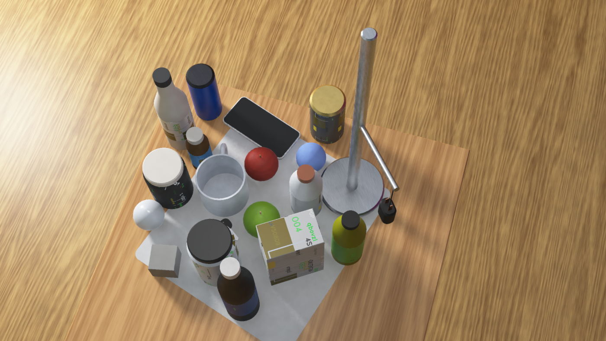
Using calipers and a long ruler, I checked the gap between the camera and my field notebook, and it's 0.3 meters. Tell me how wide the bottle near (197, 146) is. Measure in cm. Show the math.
Distance ≈ 140.0 cm
Edge pixels: (187, 150), (209, 143)
Size in the image = √((209 - 187)² + (150 - 143)²) = 23 px
Focal length ≈ 770 px
Real size = distance × size in the image / focal length = 140.0 × 23 / 770 = 4.2 cm
